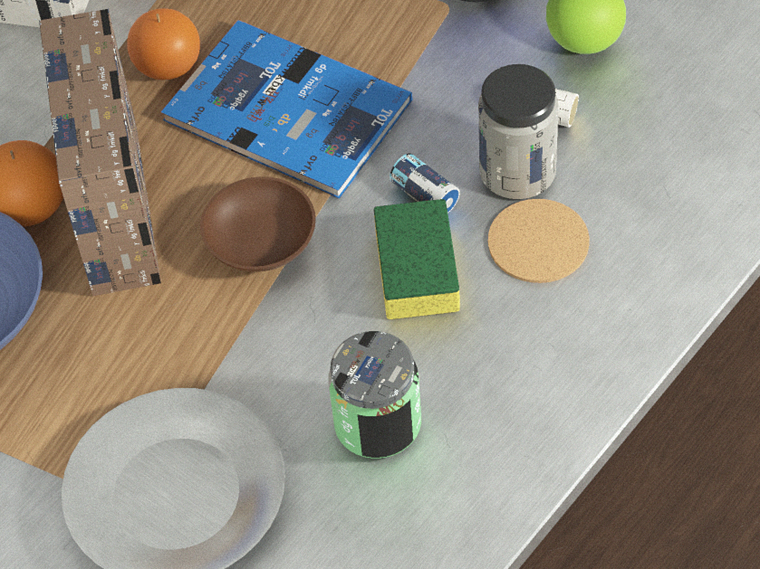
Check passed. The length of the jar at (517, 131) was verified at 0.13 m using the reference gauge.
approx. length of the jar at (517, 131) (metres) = 0.13
